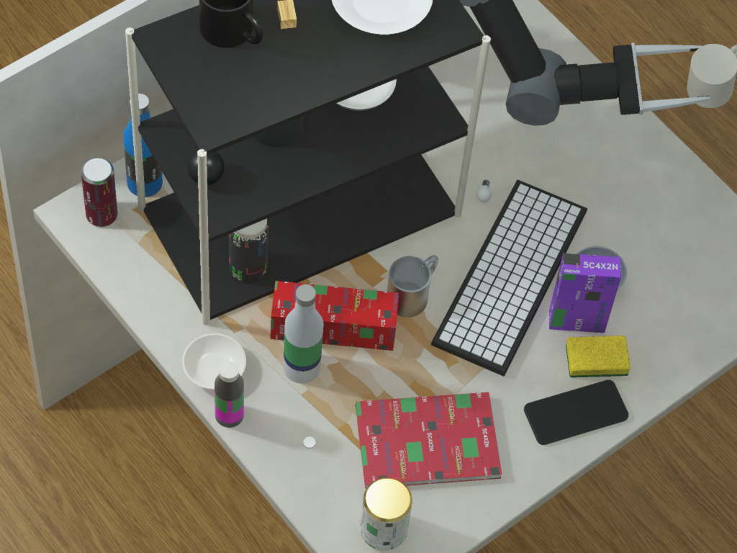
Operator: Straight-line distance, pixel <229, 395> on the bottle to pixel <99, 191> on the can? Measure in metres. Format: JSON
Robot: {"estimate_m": 0.43}
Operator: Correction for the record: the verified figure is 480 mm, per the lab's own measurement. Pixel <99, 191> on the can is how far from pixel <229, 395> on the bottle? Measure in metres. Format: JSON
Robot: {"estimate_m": 0.48}
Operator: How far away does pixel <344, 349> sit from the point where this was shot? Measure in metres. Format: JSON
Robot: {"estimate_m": 3.81}
